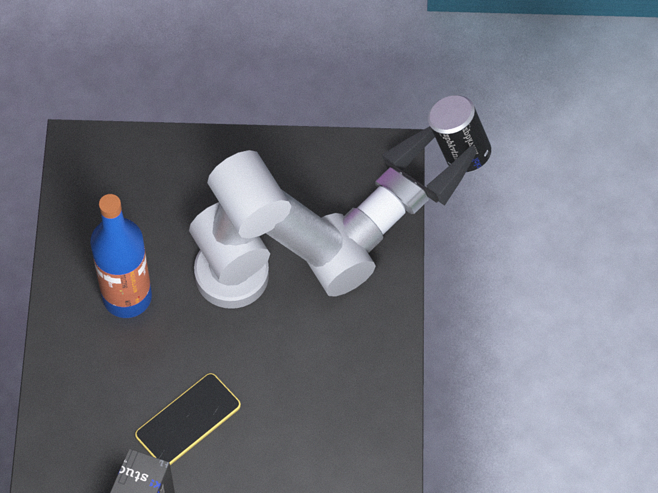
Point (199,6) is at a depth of 4.2 meters.
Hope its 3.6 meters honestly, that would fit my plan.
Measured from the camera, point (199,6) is 4.2 meters away.
